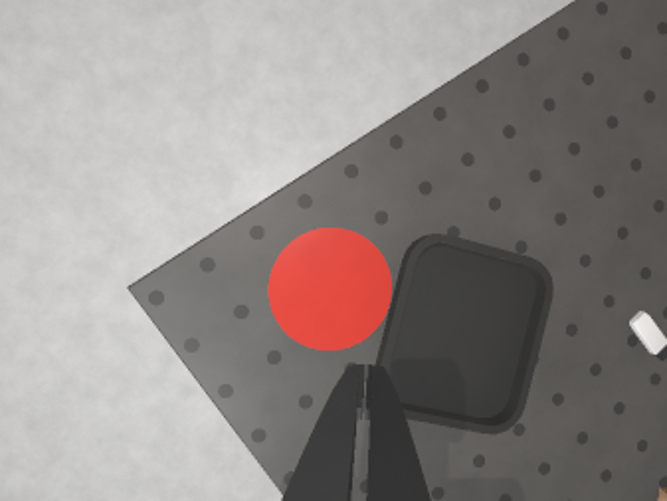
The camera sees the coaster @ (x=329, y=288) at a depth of 14 in.
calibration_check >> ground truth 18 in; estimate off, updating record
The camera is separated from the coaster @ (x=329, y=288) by 18 in.
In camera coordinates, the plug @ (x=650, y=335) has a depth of 19 in.
